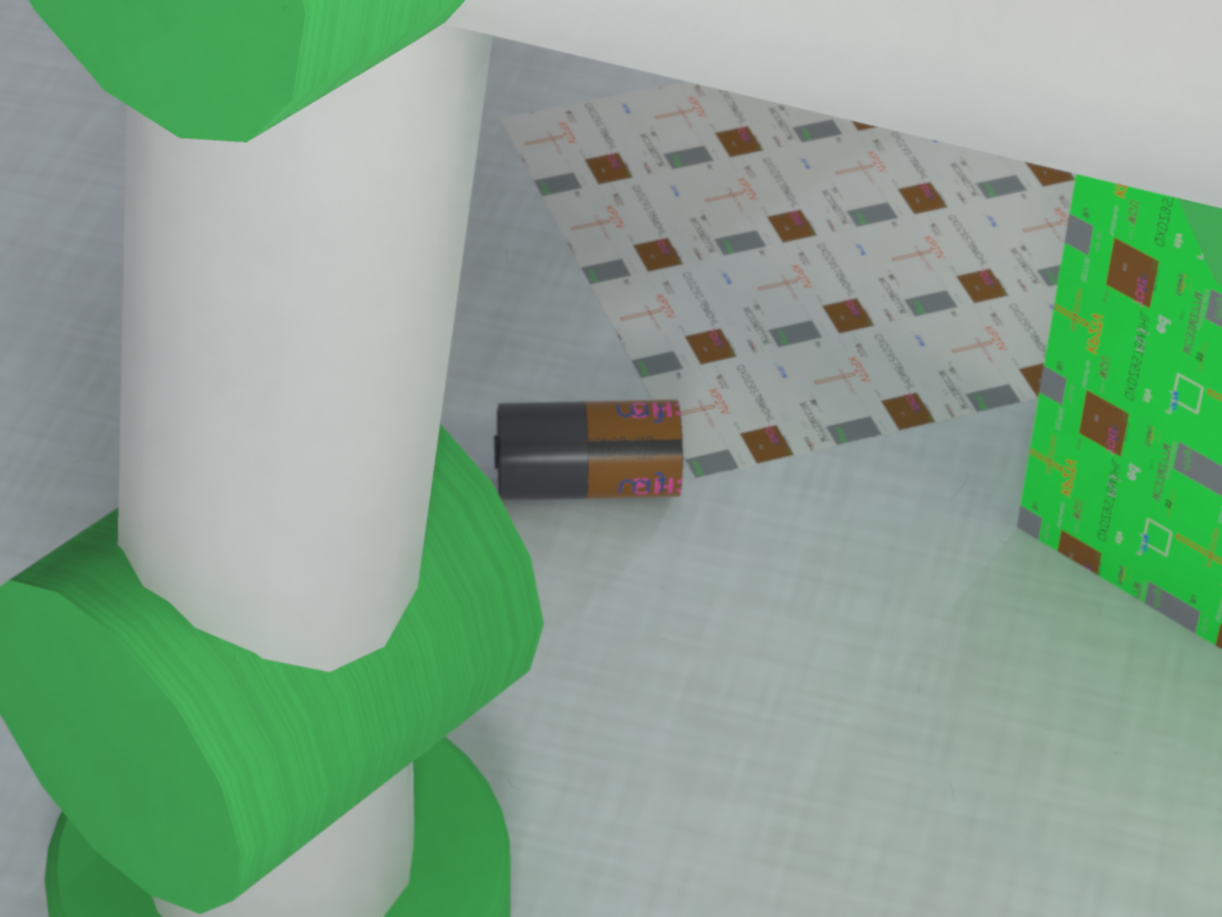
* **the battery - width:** 1.3 inches
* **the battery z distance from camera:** 40.7 inches
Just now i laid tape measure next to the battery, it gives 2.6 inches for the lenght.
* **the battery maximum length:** 2.6 inches
